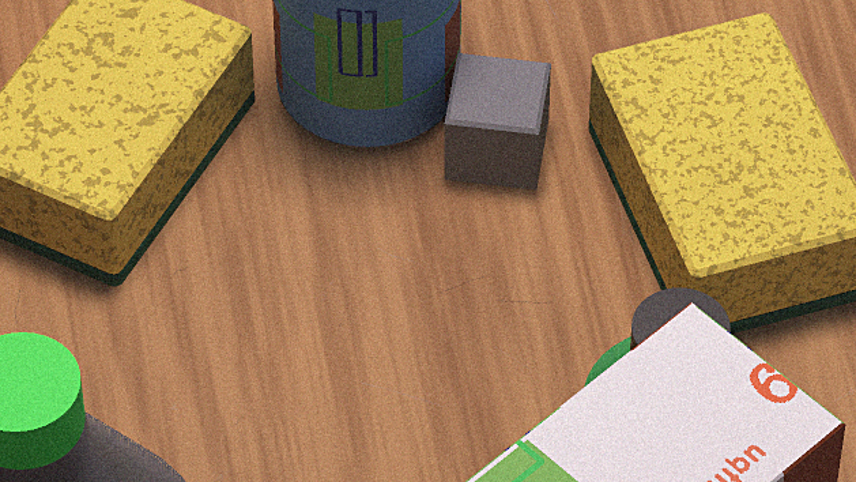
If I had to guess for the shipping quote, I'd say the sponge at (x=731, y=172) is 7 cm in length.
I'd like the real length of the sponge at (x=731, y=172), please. 11 cm
